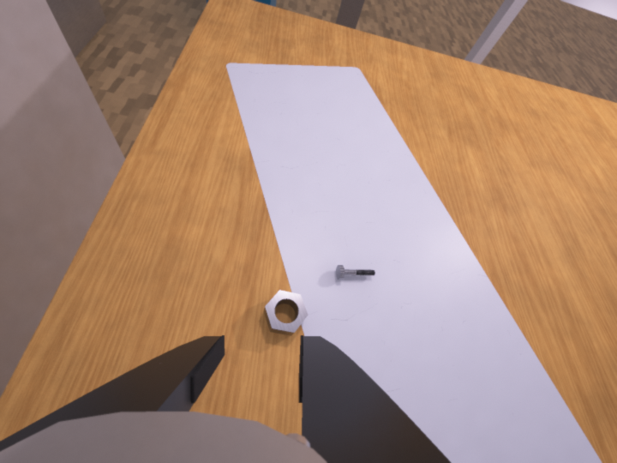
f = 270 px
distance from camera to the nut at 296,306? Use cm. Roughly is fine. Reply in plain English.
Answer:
The depth at the nut at 296,306 is 24 cm.
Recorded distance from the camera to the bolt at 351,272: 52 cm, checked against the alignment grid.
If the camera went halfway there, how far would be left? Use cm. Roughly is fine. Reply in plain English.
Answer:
It works out to 26 cm.
